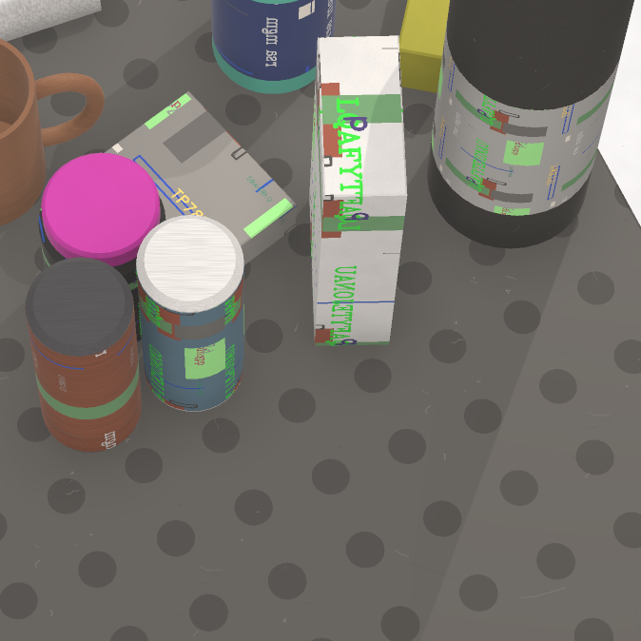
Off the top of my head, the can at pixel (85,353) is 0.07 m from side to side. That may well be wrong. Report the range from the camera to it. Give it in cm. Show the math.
Real span ≈ 5.2 cm
Opposite edges: (33, 360), (137, 349)
Apparent span = sqrt((137 - 33)^2 + (360 - 349)^2) = 105 px
Focal length ≈ 2750 px
Distance = focal length * real span / apparent span = 2750 * 5.2 / 105 = 136.2 cm
